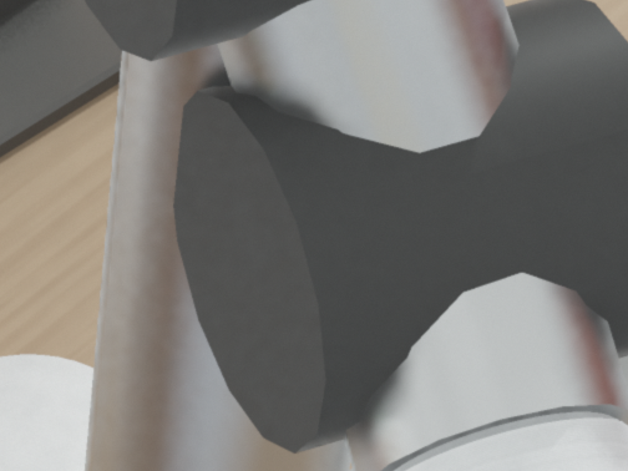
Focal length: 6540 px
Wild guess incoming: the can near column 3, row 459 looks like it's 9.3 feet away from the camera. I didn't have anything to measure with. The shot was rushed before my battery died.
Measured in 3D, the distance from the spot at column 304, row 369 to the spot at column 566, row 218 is 0.3 feet.
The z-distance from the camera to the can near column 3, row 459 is 7.5 feet.
